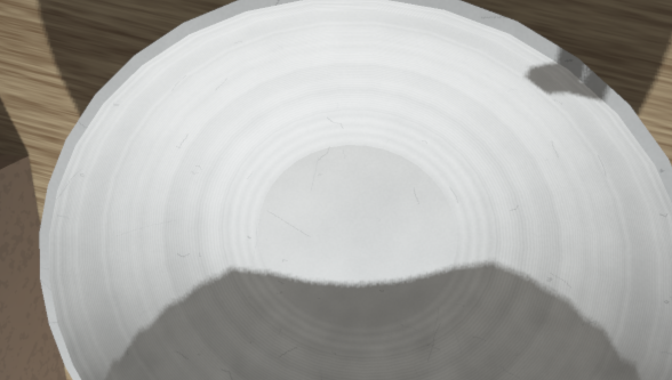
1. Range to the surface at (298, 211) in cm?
20.6 cm.
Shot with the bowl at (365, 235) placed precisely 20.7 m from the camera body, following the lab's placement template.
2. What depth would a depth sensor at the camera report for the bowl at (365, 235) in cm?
Roughly 20.7 cm. The 20.7 m figure must have the wrong number or unit.
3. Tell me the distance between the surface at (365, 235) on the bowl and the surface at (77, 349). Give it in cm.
10.5 cm.
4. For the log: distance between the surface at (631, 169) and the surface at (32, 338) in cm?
22.5 cm.
